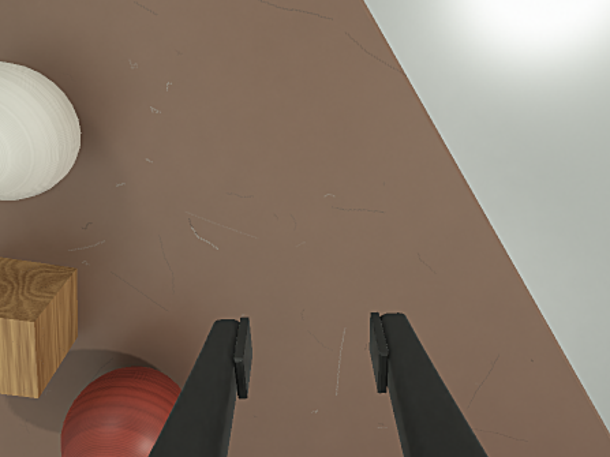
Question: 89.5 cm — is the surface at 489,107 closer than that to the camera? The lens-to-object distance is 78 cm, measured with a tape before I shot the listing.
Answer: yes

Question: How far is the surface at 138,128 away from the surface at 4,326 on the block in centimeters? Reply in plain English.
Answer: The straight-line distance between the surface at 4,326 on the block and the surface at 138,128 is 8.4 cm.

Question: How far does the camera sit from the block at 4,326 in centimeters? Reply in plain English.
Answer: The distance from the camera to the block at 4,326 is 17.7 cm.

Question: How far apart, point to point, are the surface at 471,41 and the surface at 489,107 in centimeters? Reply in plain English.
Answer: Between the surface at 471,41 and the surface at 489,107, the distance is 10.9 cm.

